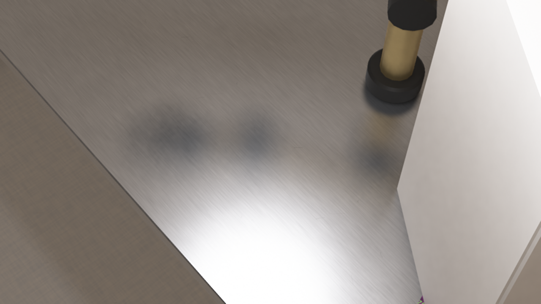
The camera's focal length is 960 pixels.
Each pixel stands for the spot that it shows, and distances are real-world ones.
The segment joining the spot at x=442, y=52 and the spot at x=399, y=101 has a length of 36.2 centimetres.
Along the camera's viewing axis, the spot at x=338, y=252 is 129.9 centimetres out.
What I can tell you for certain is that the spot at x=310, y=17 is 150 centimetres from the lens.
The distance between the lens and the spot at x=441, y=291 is 115.2 centimetres.
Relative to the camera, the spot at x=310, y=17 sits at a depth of 150 centimetres.
